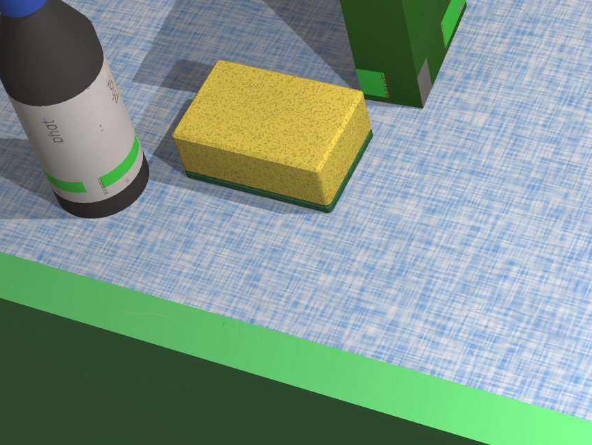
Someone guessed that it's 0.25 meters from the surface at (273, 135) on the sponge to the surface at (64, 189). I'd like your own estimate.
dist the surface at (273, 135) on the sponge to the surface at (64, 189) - 0.13 meters.
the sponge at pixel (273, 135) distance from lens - 0.98 meters.
